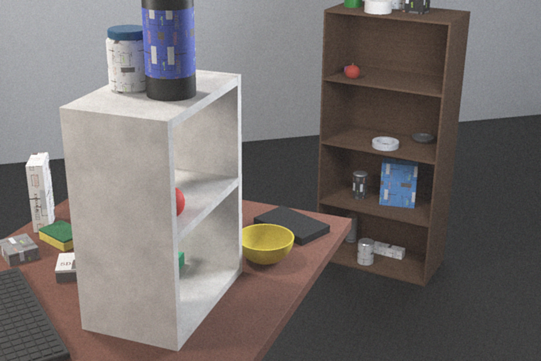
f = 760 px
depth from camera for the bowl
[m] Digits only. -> 1.74
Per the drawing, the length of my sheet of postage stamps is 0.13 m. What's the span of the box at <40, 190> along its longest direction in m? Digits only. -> 0.17
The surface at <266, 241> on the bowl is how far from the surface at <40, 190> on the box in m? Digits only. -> 0.54
